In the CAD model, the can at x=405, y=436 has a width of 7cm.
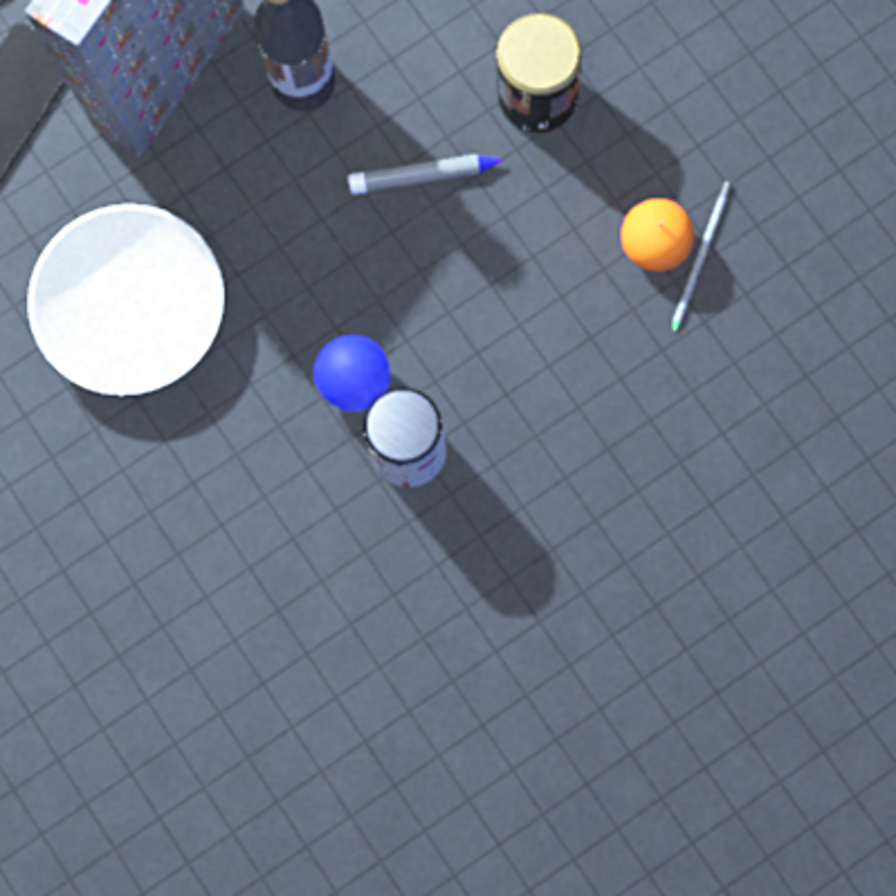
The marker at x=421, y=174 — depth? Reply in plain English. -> The camera is separated from the marker at x=421, y=174 by 205cm.
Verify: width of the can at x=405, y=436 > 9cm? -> Nope.
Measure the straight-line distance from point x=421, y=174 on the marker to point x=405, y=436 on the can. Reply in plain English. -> A string stretched from point x=421, y=174 on the marker to point x=405, y=436 on the can would measure 32cm.
